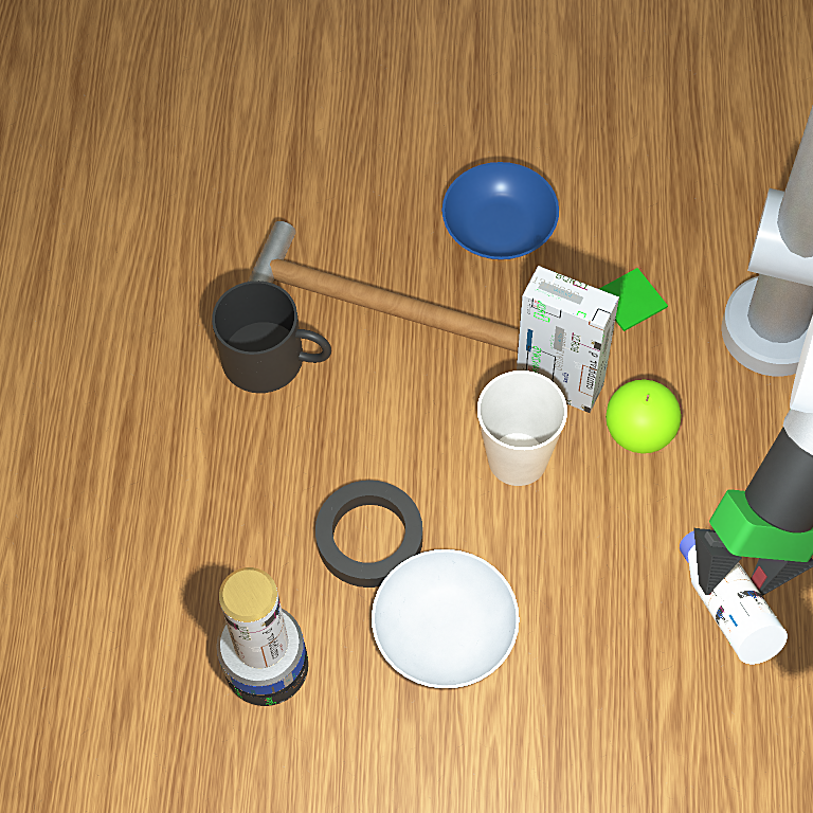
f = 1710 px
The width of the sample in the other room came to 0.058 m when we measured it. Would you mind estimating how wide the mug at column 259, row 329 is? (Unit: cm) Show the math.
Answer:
Depth: about 184.1 cm
Edge pixels: (221, 360), (297, 311)
Size in pixels = sqrt((297 - 221)^2 + (360 - 311)^2) = 90 px
Real size = depth * size in pixels / focal length = 184.1 * 90 / 1710 = 9.7 cm
